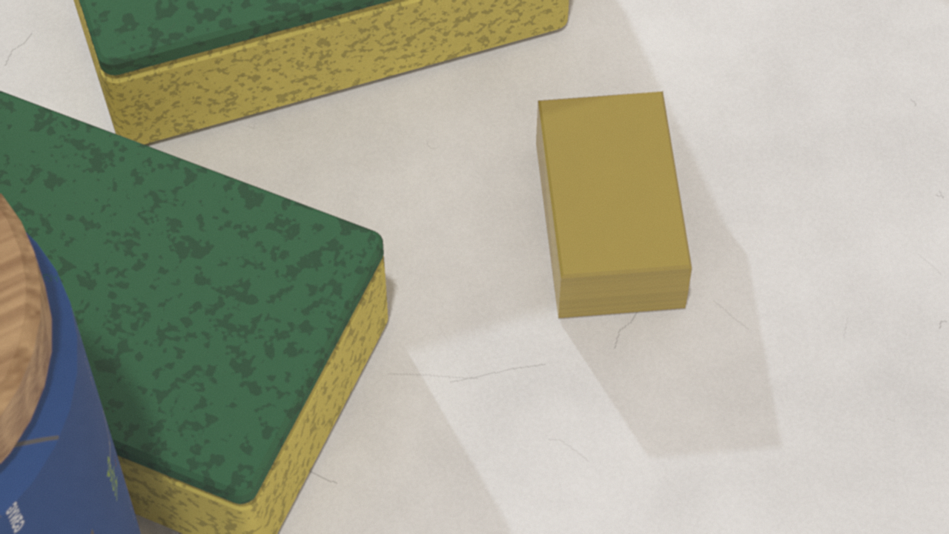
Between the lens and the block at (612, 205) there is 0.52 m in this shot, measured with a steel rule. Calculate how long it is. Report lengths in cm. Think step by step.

Distance from the camera ≈ 52.0 cm (your figure)
Edges: (600, 96), (627, 312)
Size in pixels = √((627 − 600)² + (312 − 96)²) = 218 px
Focal length ≈ 2260 px
Real size = distance from the camera × size in pixels / focal length = 52.0 × 218 / 2260 = 5.0 cm
